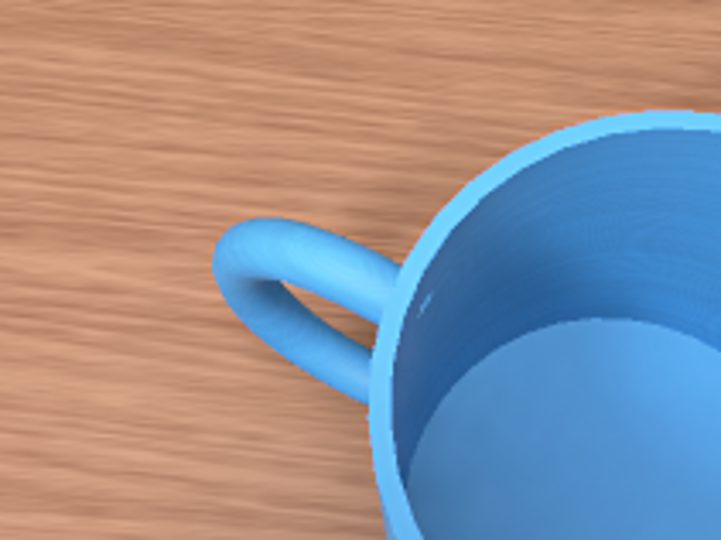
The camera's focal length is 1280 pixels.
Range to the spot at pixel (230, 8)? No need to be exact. 0.3 metres.
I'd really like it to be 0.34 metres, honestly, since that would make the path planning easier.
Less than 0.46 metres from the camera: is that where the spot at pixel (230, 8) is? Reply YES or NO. YES.
